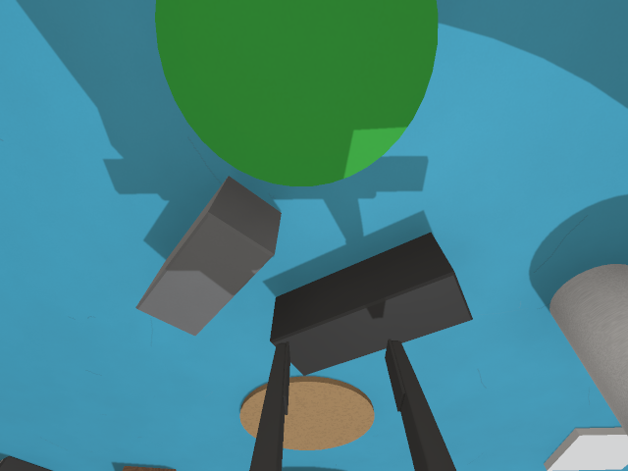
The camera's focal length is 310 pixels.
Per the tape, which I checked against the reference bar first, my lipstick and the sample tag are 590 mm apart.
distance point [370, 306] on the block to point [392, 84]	95 mm
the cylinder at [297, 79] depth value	63 mm
